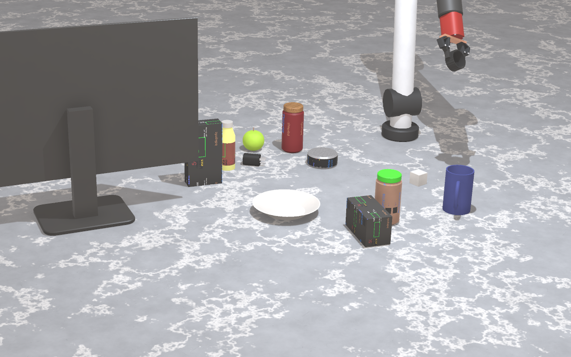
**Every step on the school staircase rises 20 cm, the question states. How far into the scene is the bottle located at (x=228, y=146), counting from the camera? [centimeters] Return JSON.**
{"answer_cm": 272}

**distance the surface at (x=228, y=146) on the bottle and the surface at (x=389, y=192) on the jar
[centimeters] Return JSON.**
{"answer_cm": 53}

